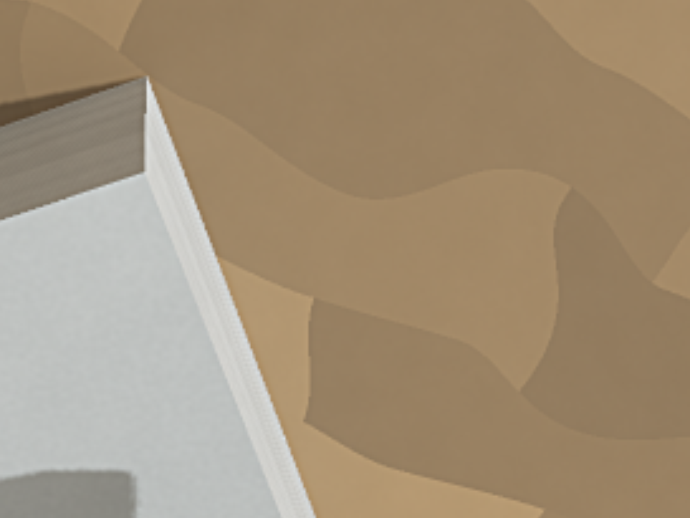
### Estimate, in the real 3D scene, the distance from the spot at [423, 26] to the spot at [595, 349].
approx. 3.8 centimetres

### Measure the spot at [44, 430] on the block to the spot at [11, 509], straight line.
approx. 0.9 centimetres

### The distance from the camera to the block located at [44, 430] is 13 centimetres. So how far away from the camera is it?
13 centimetres

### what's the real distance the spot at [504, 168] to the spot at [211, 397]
approx. 3.9 centimetres

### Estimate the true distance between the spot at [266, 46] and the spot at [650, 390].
approx. 5.7 centimetres

